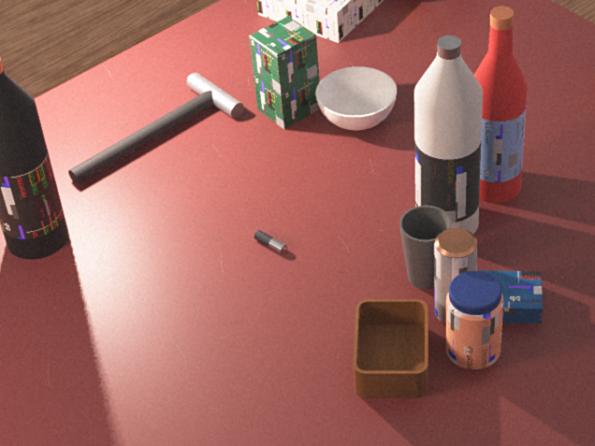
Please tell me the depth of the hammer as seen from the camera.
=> 2.05 m
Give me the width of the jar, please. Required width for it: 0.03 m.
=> 0.07 m
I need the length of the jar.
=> 0.13 m
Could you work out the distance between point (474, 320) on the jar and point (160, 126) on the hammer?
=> 0.66 m
